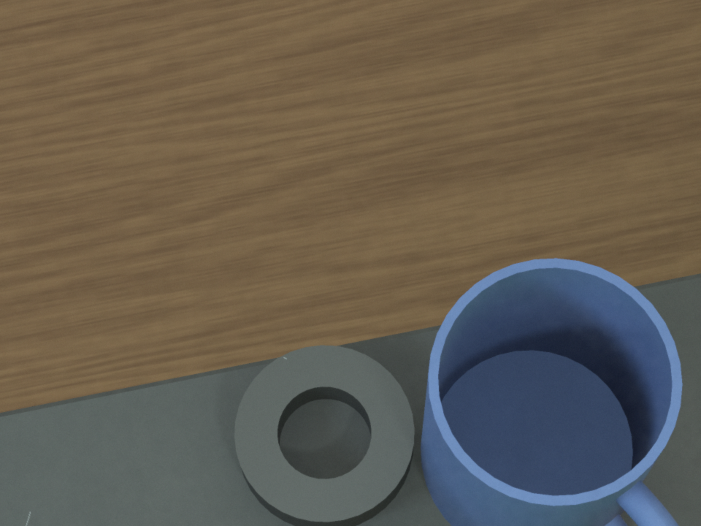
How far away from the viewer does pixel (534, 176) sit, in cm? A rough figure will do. ~160 cm
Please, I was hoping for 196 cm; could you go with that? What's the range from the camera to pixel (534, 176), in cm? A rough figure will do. ~160 cm
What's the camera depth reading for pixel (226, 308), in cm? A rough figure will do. ~158 cm
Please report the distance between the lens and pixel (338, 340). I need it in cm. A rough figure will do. ~157 cm
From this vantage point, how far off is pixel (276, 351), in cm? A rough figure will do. ~157 cm
